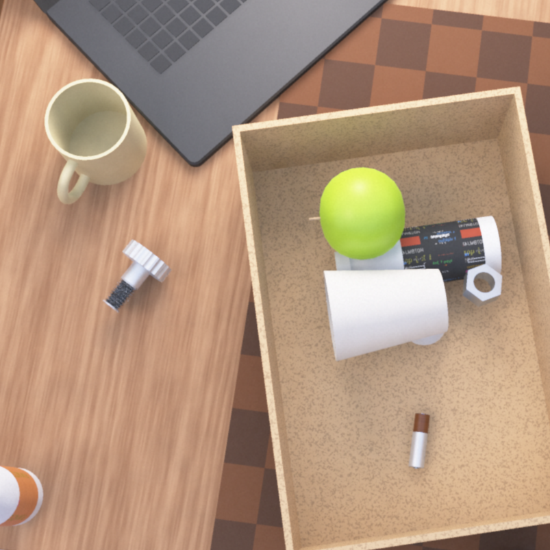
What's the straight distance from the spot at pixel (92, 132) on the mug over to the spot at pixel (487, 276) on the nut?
423 mm
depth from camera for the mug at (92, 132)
1056 mm
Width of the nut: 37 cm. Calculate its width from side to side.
That 37 cm doesn't fit this picture. I'd estimate 37 mm.
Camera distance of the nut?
971 mm
